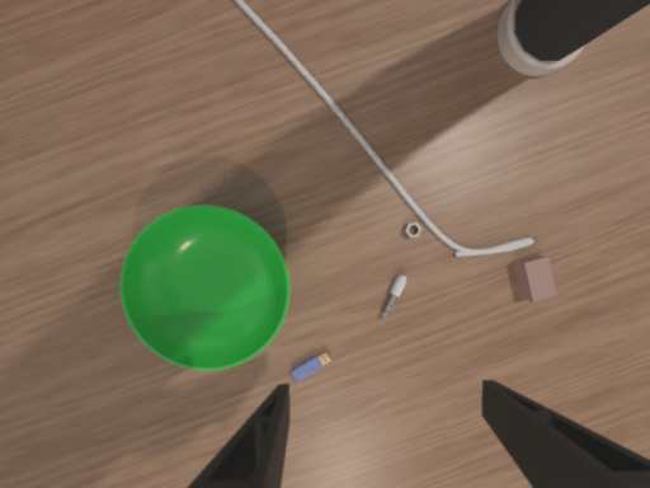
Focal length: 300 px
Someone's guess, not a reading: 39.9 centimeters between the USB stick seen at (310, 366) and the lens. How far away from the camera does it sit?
Roughly 34.5 centimeters
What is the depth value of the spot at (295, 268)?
Roughly 34.5 centimeters
